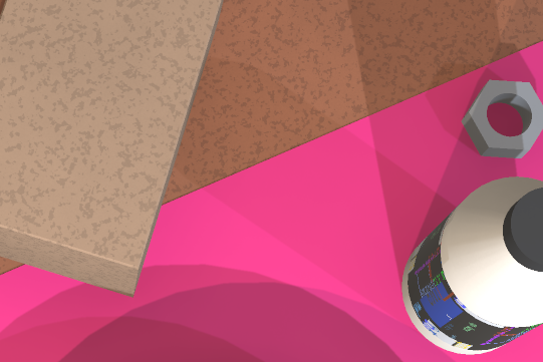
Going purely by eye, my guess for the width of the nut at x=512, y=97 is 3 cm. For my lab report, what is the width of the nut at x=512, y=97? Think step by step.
Depth ~ 79.7 cm
Edge pixels: (474, 99), (536, 139)
Apparent span = sqrt((536 - 474)**2 + (139 - 99)**2) = 74 px
Focal length ~ 1750 px
Real span = depth * apparent span / focal length = 79.7 * 74 / 1750 = 3.4 cm
